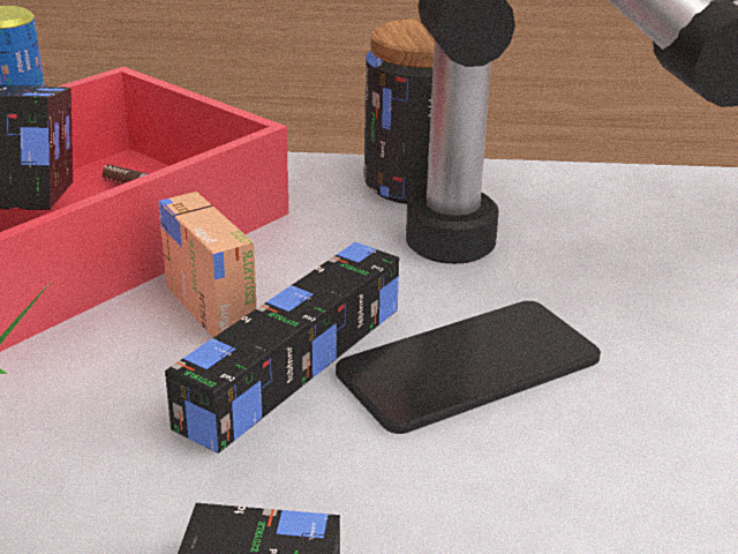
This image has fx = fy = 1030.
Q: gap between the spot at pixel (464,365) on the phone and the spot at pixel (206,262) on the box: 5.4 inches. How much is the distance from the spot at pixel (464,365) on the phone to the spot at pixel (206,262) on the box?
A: 5.4 inches
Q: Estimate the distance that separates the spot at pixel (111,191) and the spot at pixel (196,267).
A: 2.6 inches
